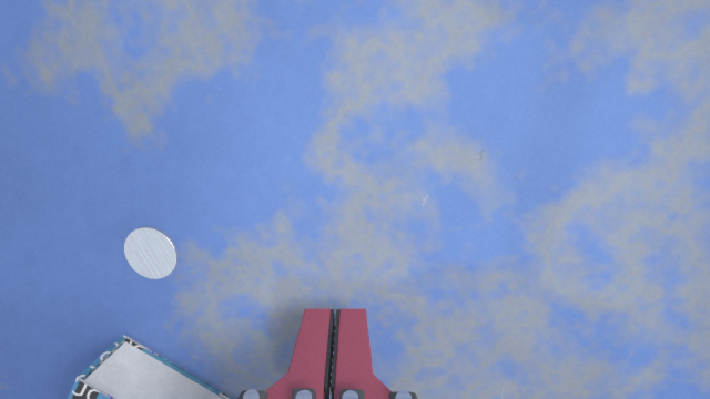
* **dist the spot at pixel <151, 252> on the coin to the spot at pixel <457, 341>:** 130 millimetres
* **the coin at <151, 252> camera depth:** 174 millimetres
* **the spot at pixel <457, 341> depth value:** 170 millimetres
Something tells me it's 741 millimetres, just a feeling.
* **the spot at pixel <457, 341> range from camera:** 170 millimetres
